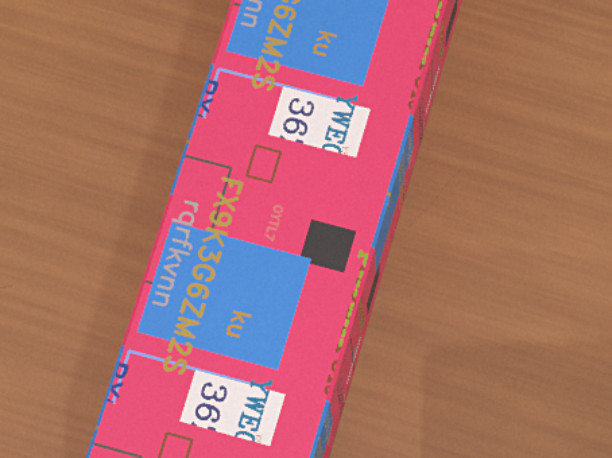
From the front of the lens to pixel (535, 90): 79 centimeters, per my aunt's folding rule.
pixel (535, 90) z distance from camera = 79 centimeters
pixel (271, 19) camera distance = 75 centimeters
